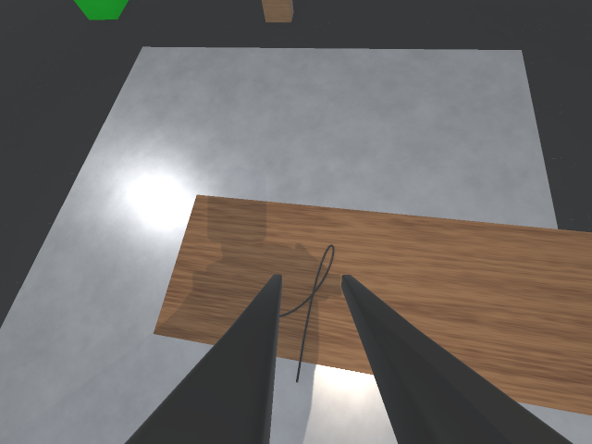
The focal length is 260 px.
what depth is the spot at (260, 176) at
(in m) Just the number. 0.488
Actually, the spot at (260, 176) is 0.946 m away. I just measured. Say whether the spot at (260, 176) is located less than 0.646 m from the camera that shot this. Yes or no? No.
